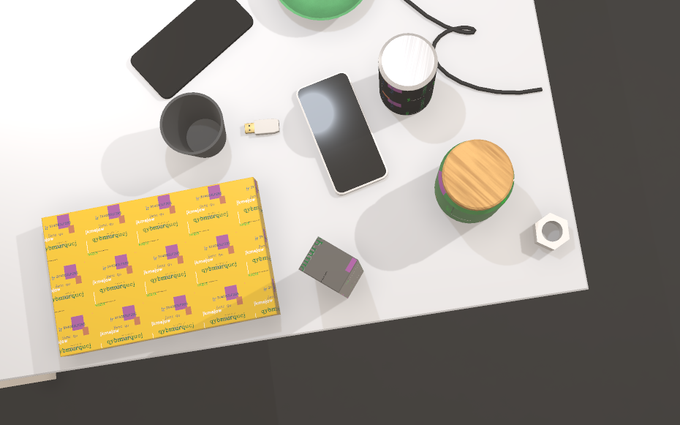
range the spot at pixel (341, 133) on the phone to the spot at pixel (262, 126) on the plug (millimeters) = 97
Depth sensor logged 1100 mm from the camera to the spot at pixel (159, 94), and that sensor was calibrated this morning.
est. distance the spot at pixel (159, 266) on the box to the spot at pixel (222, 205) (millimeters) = 103
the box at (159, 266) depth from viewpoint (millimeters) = 1036
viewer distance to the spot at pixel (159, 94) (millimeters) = 1100
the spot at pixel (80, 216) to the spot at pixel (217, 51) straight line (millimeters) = 263
